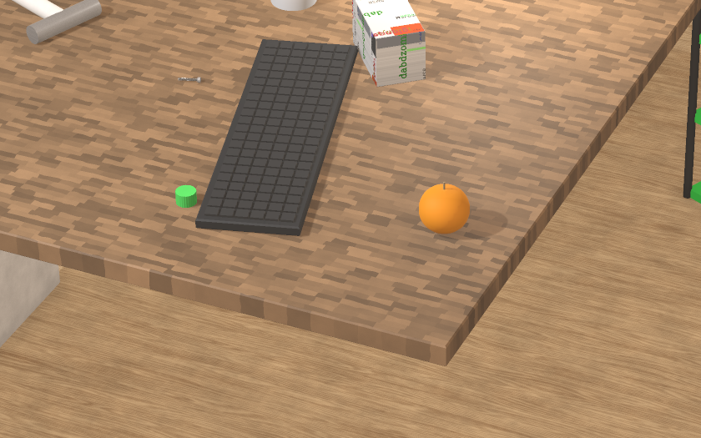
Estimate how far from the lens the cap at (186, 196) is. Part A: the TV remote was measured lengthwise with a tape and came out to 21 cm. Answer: 361 cm
